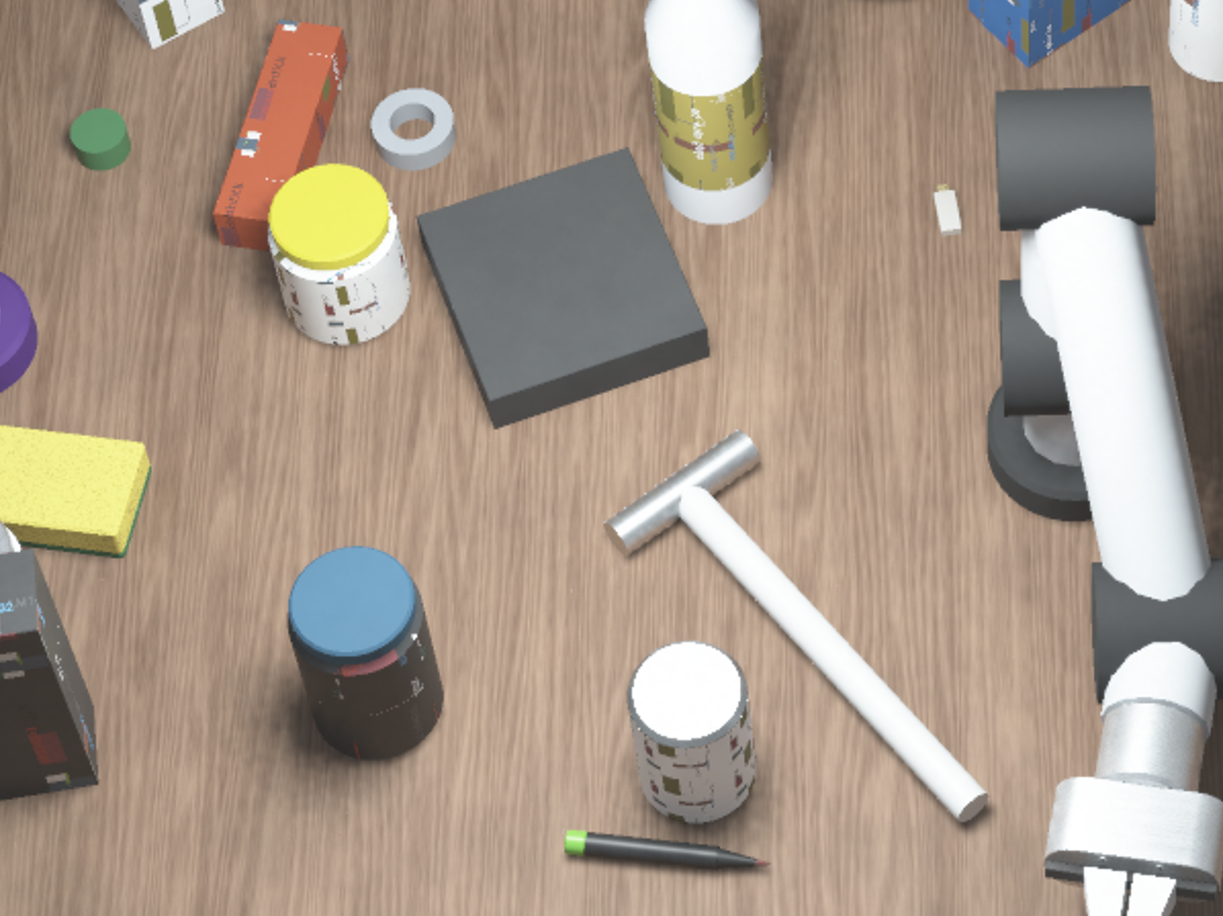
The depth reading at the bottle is 2.72 metres.
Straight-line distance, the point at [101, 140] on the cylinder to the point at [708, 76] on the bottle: 0.47 metres.
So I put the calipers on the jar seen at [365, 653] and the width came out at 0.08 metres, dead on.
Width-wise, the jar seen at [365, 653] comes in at 0.08 metres.
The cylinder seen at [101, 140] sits 2.81 metres from the camera.
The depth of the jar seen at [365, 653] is 2.45 metres.
